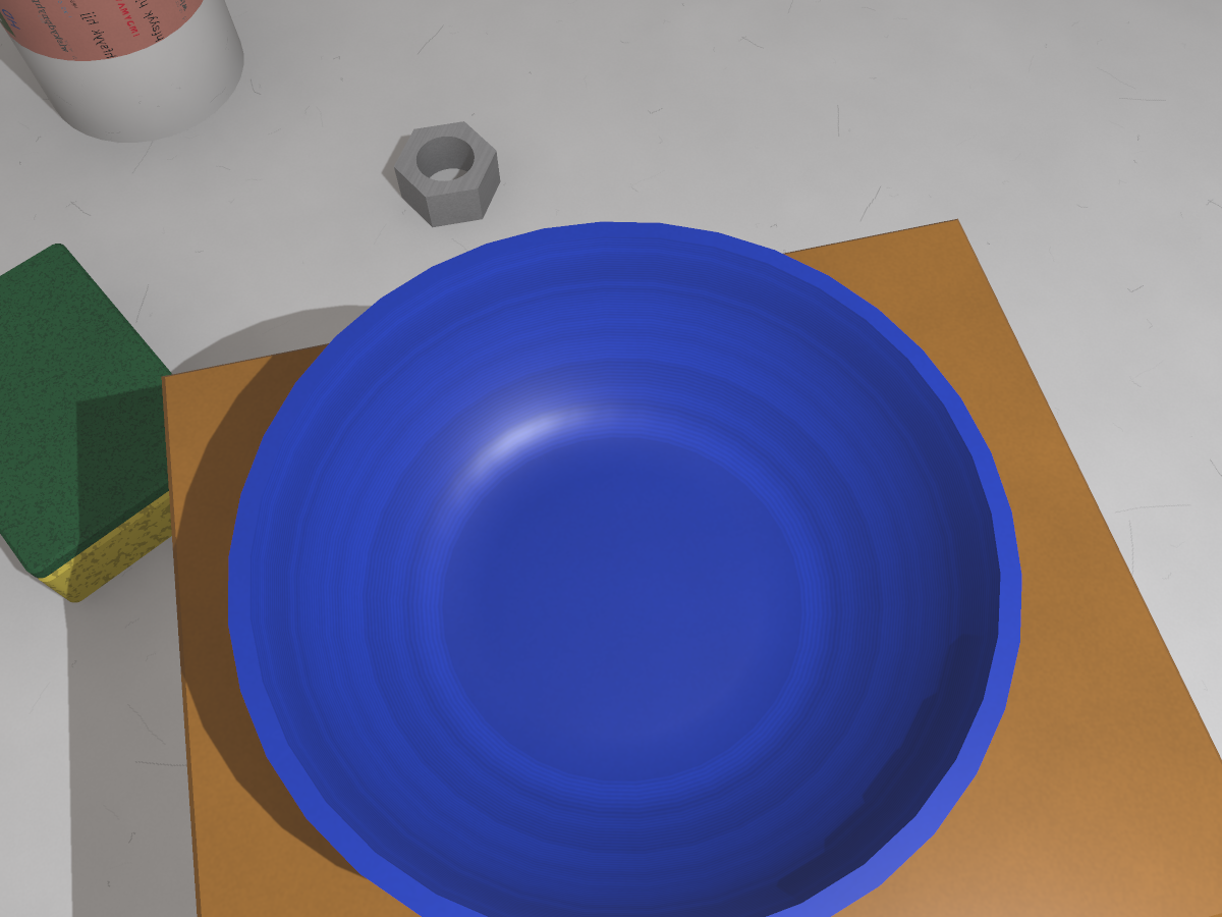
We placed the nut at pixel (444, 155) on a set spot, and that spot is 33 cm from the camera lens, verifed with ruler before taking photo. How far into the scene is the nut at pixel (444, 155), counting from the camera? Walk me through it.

Depth = 33.0 cm, as given
No estimate is needed, so the answer is 33.0 cm.
